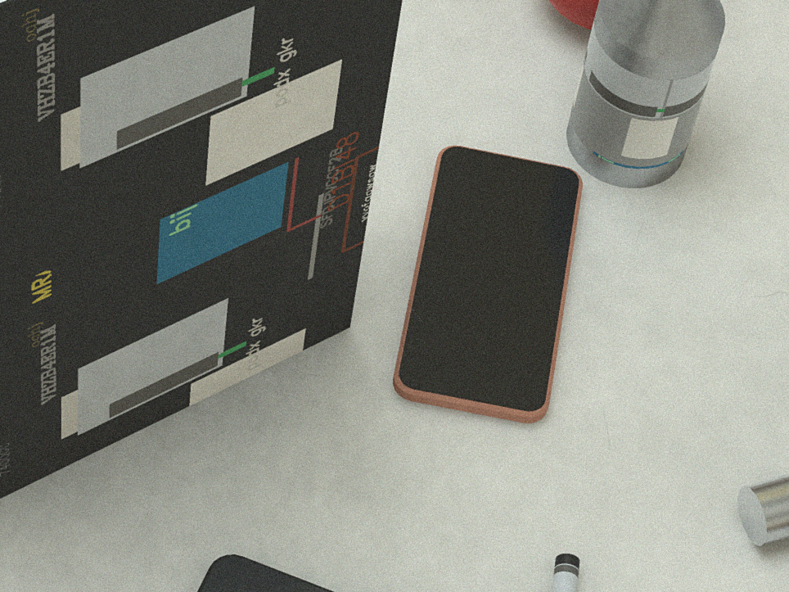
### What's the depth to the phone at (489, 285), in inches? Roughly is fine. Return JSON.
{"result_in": 45}

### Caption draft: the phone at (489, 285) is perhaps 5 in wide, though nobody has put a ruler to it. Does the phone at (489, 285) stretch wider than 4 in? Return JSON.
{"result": false}

